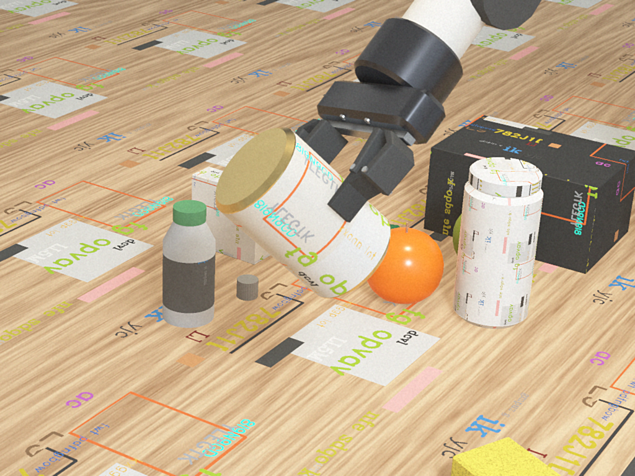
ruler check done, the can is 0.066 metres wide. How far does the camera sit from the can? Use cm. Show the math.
Real span = 6.6 cm, as given
Opposite edges: (269, 253), (338, 175)
Apparent span = √((338 - 269)² + (253 - 175)²) = 104 px
Focal length ≈ 1380 px
Distance from the camera = focal length · real span / apparent span = 1380 · 6.6 / 104 = 87.6 cm
